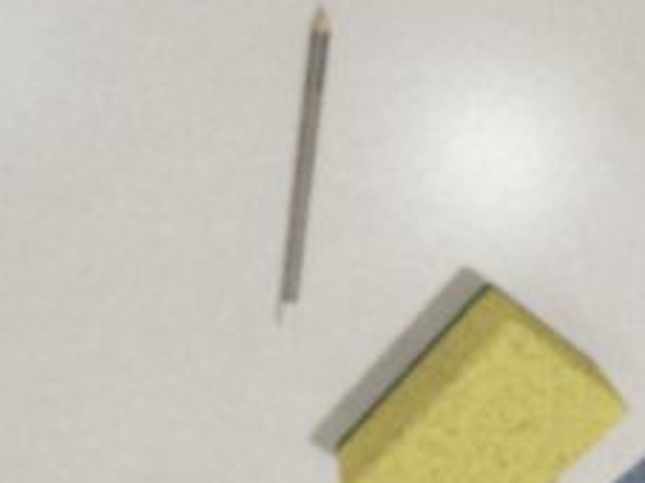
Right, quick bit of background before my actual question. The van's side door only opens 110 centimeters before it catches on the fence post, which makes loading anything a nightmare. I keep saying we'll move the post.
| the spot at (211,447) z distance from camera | 38 centimeters. |
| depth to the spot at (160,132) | 33 centimeters. |
